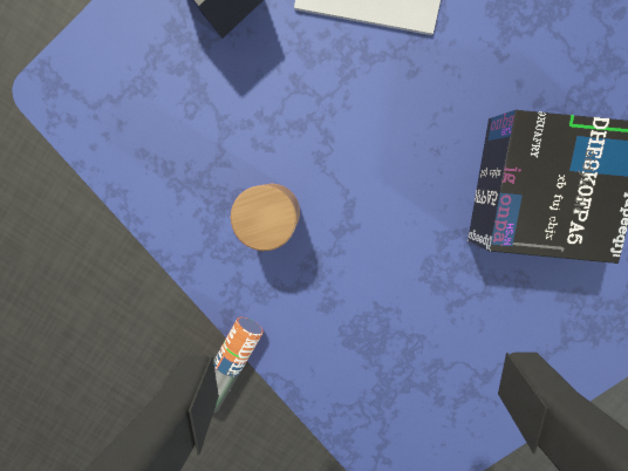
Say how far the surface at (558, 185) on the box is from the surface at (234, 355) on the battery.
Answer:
230 mm
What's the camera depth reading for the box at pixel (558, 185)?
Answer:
219 mm
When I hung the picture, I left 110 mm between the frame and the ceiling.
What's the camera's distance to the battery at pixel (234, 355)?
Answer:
255 mm
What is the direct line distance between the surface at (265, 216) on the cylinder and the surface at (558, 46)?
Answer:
216 mm
